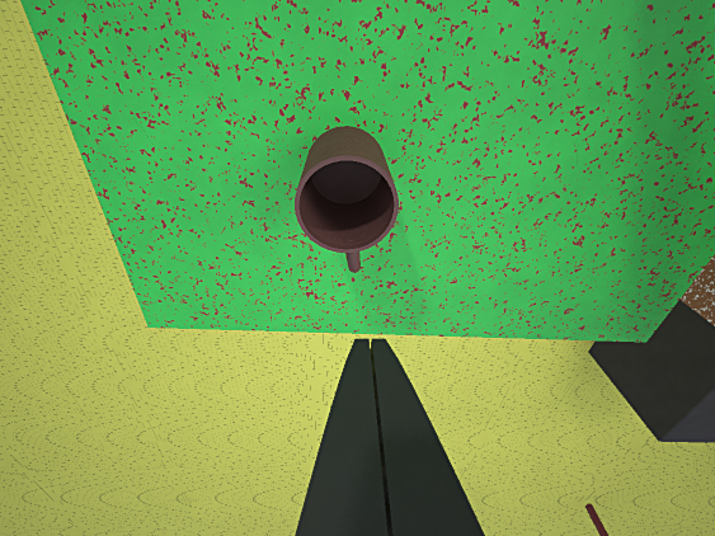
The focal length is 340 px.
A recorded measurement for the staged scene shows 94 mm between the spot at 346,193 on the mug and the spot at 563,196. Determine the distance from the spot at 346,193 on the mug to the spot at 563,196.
94 mm

